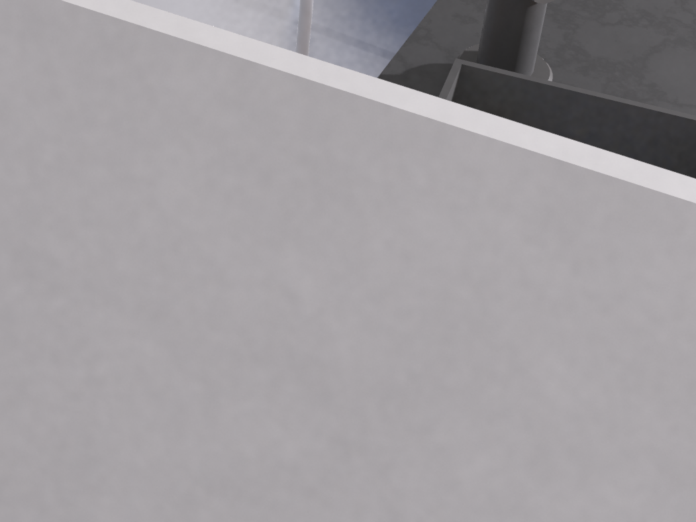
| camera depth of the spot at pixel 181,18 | 84.8 centimetres |
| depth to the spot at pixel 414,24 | 349.7 centimetres |
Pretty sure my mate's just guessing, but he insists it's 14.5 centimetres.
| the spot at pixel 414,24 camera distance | 349.7 centimetres |
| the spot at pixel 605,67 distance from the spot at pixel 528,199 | 118.8 centimetres |
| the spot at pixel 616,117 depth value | 168.8 centimetres |
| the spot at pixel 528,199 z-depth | 80.4 centimetres |
